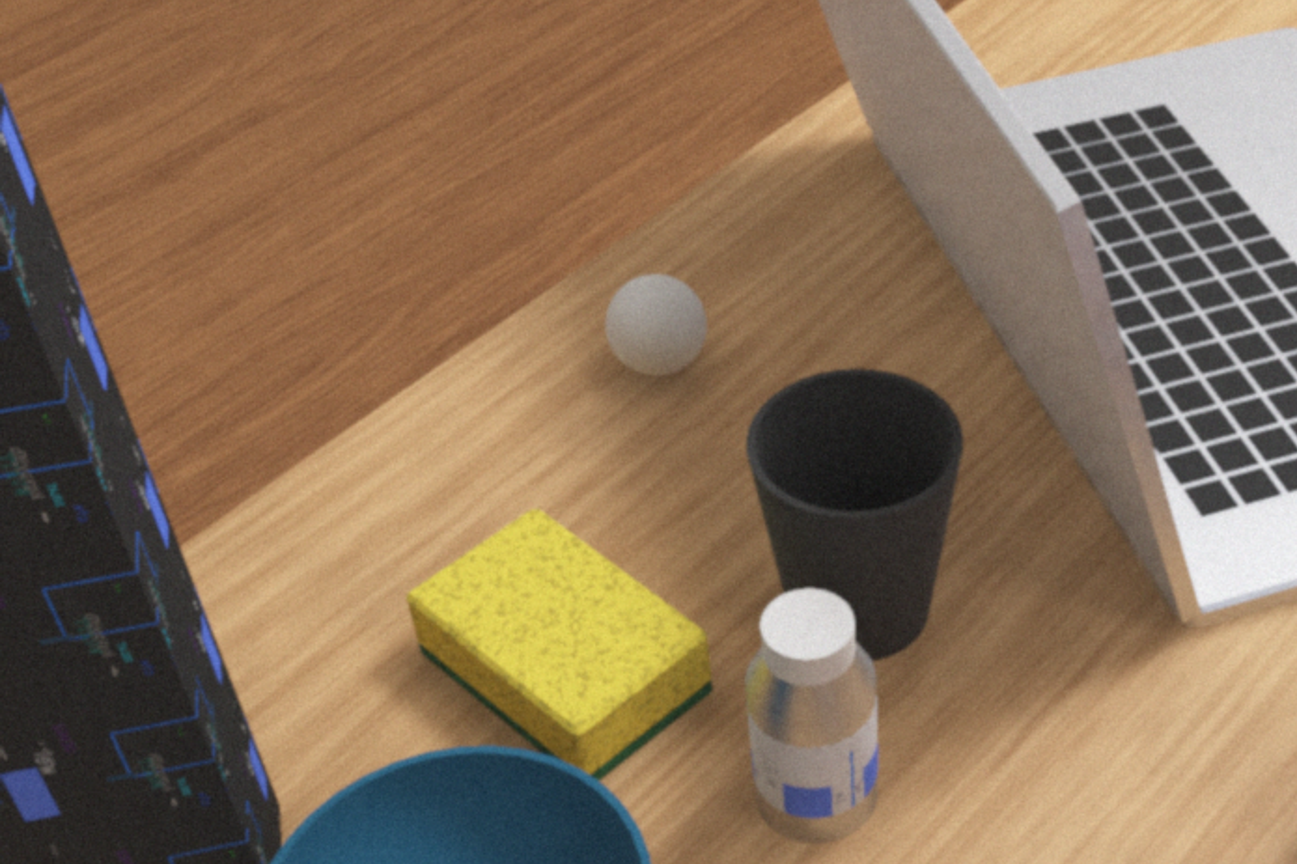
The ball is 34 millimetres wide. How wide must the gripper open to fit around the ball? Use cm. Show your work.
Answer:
Actual size = 3.4 cm (your figure)
So the width is 3.4 cm.
